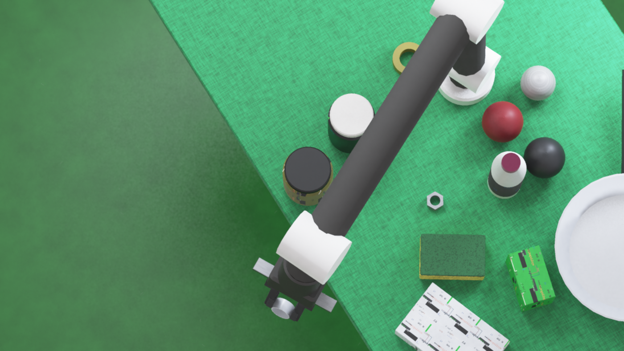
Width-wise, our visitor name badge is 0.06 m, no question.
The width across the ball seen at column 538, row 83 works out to 0.06 m.
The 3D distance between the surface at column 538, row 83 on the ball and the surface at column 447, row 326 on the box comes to 0.42 m.
